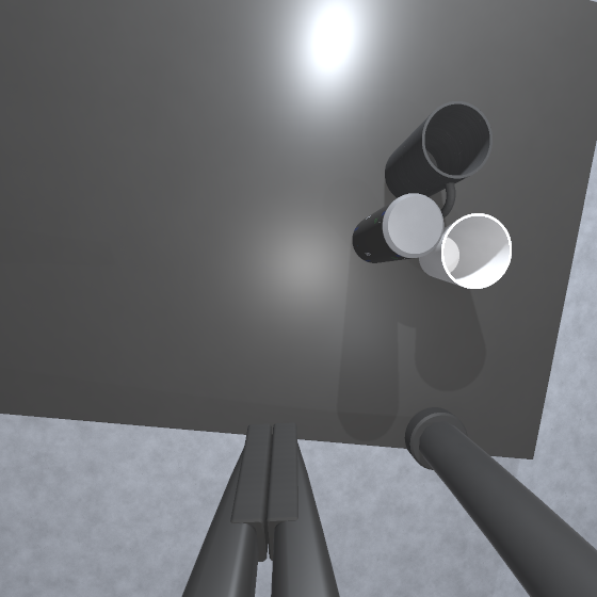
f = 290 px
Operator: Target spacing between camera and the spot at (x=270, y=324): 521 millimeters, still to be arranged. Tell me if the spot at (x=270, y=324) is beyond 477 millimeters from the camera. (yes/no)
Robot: no
